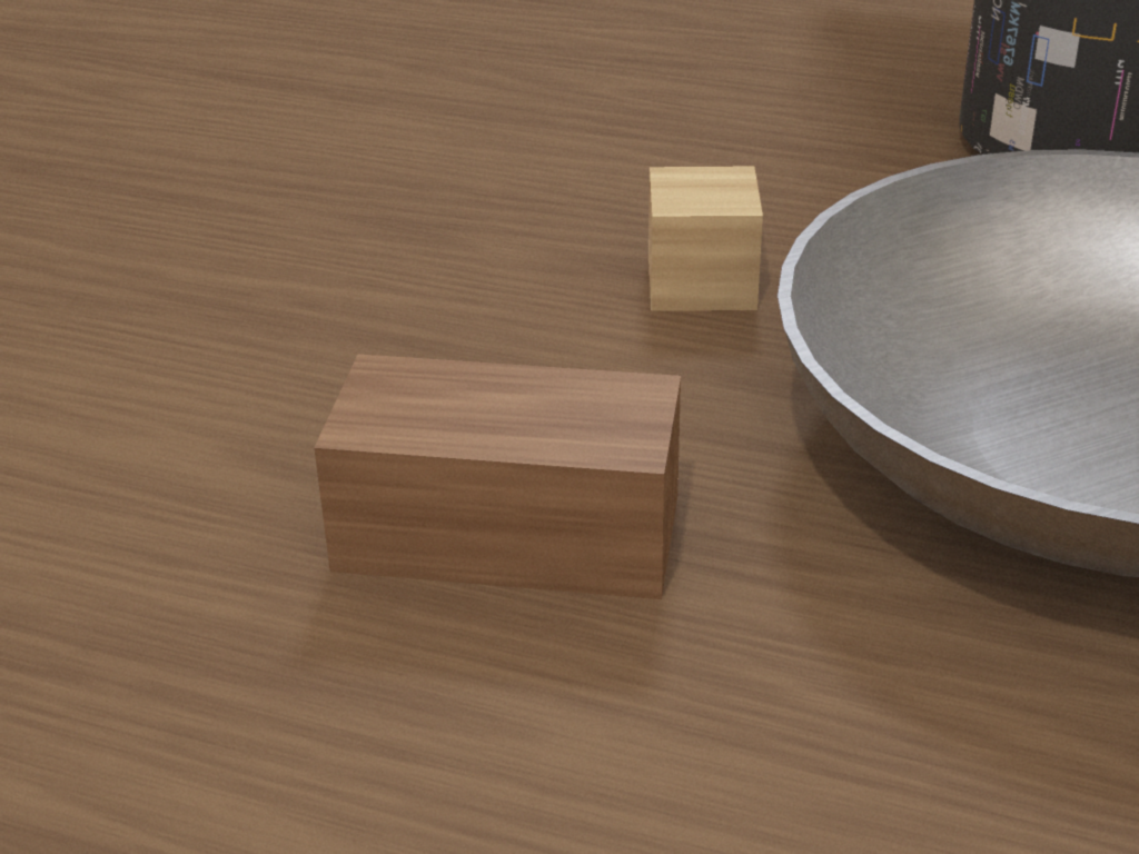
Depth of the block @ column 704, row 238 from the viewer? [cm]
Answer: Looks like 46.6 cm.
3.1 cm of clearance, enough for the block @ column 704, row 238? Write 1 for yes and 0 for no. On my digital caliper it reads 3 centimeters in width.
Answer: 1
